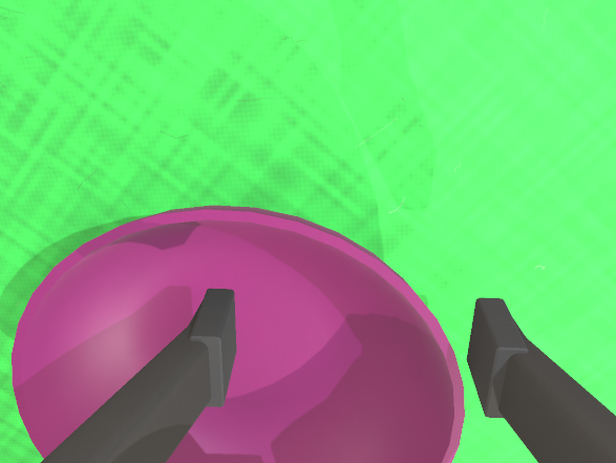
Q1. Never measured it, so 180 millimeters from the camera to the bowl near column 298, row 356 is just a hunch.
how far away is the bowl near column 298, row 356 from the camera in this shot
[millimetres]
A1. 218 millimeters

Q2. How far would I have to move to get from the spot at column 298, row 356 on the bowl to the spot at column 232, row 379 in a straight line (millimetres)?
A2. 27 millimeters

